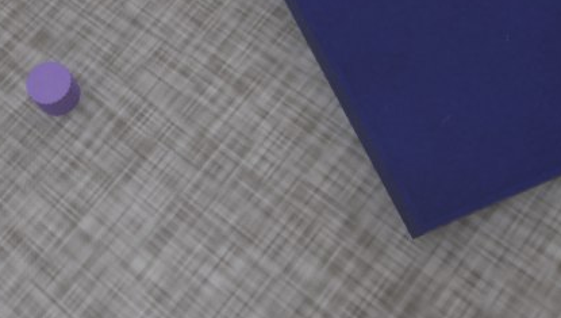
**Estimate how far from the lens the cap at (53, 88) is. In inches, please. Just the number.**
8.3

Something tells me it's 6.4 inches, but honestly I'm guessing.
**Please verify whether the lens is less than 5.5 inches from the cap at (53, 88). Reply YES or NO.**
NO

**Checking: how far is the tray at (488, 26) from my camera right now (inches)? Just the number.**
9.2

